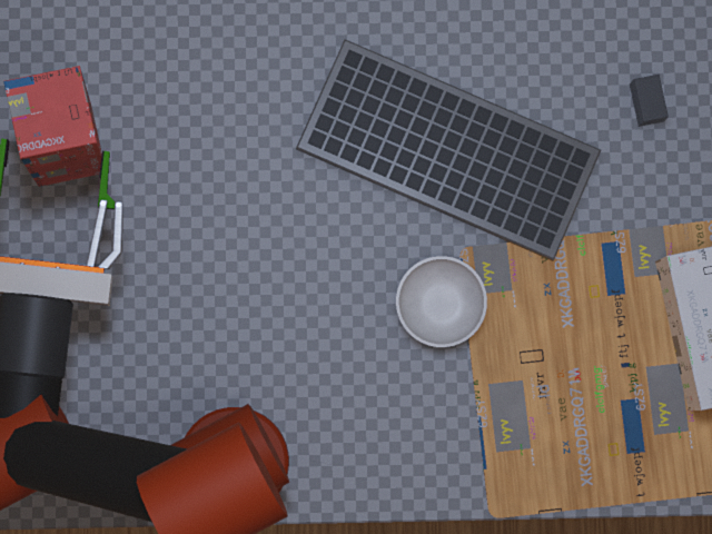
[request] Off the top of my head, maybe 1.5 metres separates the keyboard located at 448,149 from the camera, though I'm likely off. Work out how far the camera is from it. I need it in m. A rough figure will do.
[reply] The camera is 1.7 metres from the keyboard located at 448,149.
